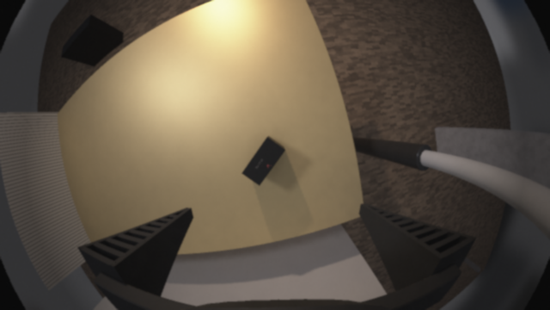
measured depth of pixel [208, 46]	44.3 cm
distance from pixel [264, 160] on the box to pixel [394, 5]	213.7 cm
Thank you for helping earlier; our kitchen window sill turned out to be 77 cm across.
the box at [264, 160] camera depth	39.3 cm
